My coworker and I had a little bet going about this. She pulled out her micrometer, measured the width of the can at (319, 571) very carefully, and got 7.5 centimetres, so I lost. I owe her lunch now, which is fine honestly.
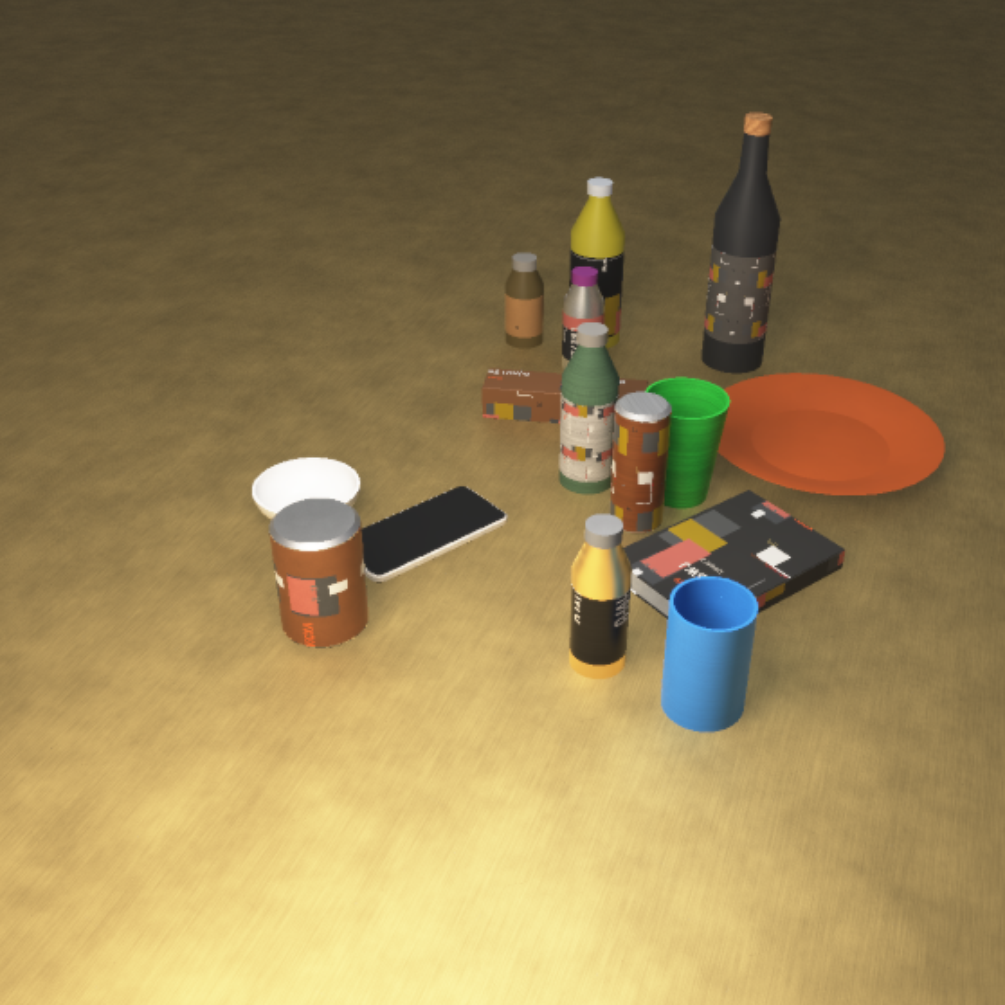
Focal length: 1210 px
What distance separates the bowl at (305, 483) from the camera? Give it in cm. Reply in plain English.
The camera is 128.4 centimetres from the bowl at (305, 483).
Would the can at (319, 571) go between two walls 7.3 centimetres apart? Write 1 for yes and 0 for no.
0
